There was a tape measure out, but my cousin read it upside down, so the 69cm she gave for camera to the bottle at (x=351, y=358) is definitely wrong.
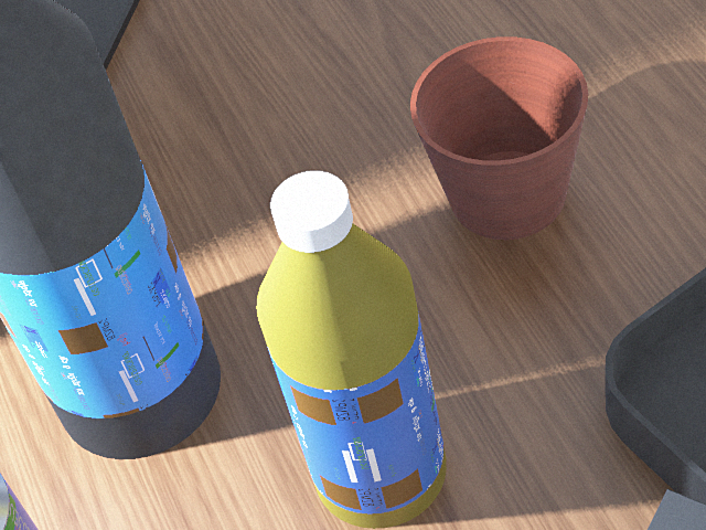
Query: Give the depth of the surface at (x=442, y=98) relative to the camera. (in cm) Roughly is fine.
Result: 78cm.
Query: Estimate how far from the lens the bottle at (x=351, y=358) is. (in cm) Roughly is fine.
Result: 58cm.
